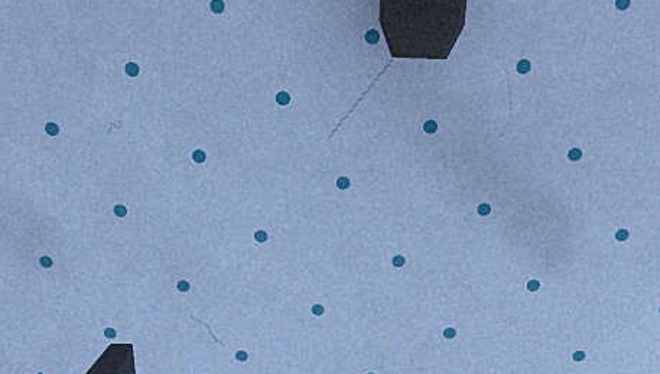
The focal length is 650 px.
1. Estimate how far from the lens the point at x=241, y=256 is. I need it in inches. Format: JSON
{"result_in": 5.4}
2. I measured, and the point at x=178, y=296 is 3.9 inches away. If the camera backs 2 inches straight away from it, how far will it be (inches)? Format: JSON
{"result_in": 5.9}
